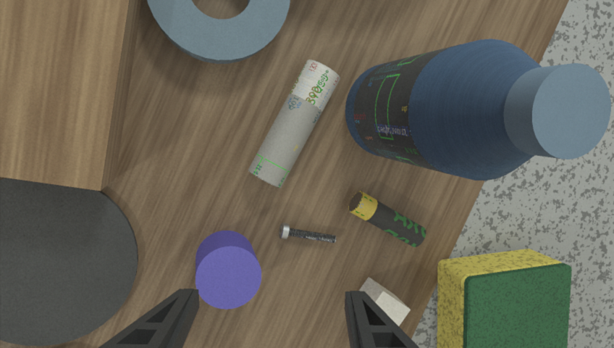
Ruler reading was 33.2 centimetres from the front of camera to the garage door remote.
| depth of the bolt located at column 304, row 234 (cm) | 26.1 |
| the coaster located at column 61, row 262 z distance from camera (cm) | 23.3 |
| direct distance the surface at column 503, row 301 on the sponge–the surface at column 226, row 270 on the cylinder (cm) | 16.7 |
